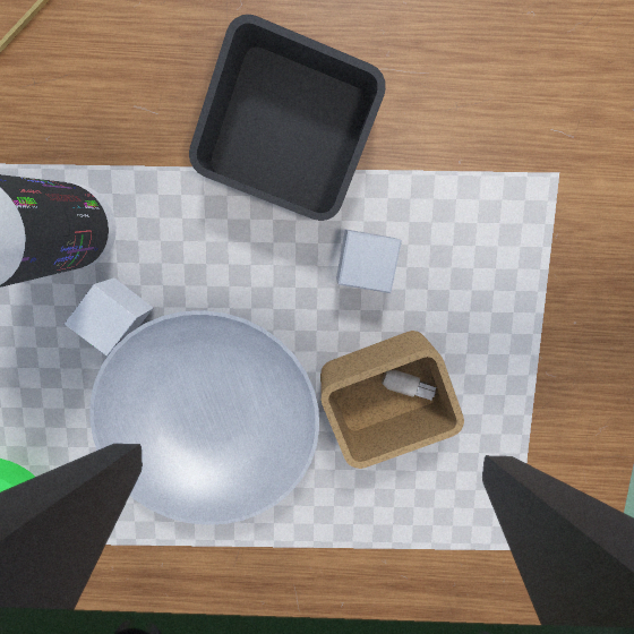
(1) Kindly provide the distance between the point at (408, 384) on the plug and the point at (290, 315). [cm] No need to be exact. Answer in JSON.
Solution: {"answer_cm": 11}
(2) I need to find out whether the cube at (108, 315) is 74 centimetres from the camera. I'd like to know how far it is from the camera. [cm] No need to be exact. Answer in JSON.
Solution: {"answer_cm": 37}
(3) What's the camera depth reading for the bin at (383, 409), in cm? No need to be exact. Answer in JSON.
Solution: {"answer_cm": 42}
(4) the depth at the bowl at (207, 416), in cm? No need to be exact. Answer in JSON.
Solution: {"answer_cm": 43}
